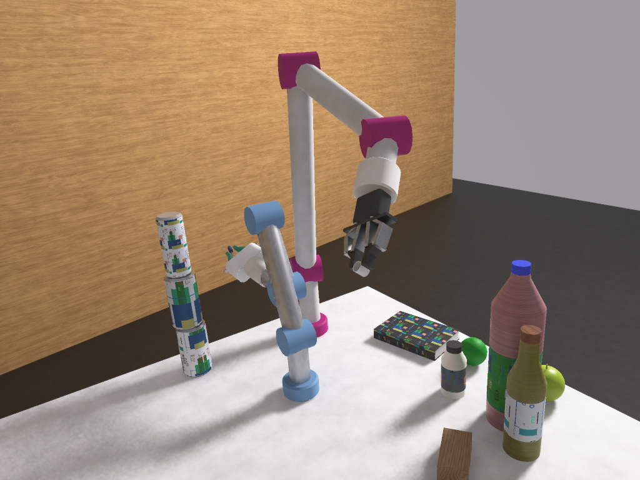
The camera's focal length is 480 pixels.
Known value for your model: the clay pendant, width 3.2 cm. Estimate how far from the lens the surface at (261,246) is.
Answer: about 96.5 cm
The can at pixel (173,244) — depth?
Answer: about 99 cm
